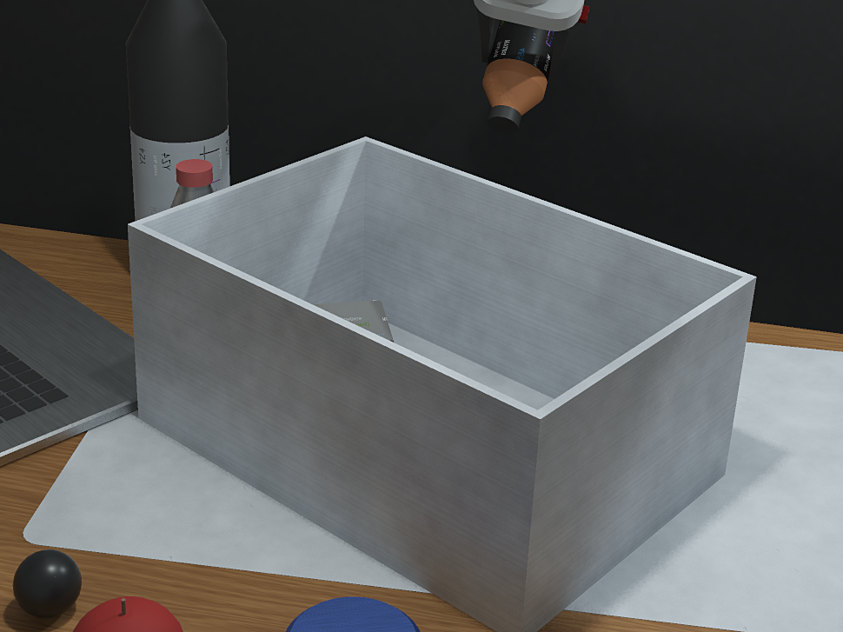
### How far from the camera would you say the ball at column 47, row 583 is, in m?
Close to 0.871m.

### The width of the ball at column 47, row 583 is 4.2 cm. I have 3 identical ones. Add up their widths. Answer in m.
That would be 0.126m.

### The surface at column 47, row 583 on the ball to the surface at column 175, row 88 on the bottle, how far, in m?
0.485m

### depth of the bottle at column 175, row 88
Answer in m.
It's 1.216m away.

